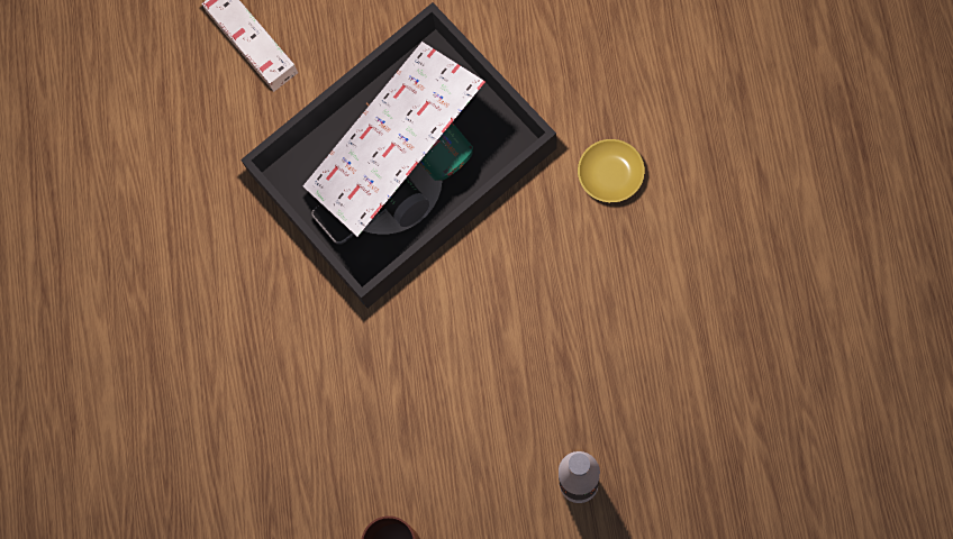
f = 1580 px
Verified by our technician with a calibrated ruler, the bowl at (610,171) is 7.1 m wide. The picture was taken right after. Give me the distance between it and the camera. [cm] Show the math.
7.1 m can't be right, so I'll go by the picture.
Real size ≈ 10.4 cm
Edges: (578, 170), (643, 170)
Size in the image = 643 - 578 = 65 px
Distance = focal length × real size / size in the image = 1580 × 10.4 / 65 = 252.8 cm
